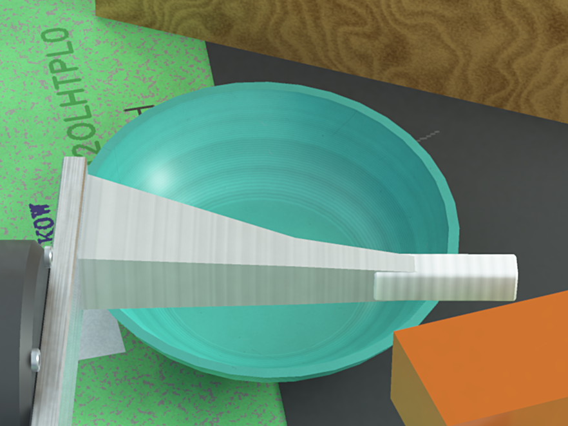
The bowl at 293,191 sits 0.712 m from the camera.
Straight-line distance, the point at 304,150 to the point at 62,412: 0.216 m.
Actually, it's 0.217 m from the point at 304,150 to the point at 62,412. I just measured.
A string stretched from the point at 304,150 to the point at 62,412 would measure 0.217 m.
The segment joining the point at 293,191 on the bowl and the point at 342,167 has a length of 0.017 m.
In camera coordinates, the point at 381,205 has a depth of 0.706 m.
